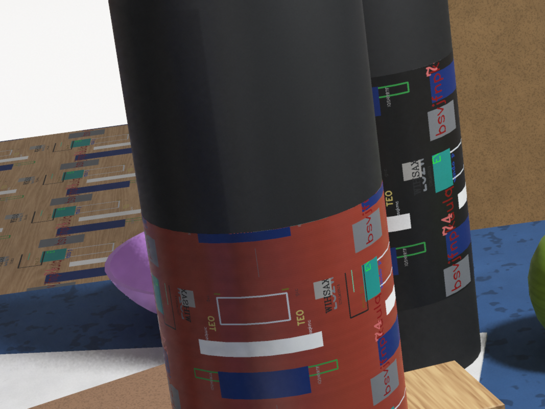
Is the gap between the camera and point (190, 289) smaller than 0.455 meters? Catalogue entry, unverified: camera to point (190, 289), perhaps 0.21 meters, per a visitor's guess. no
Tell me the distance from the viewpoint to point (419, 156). around 0.763 meters
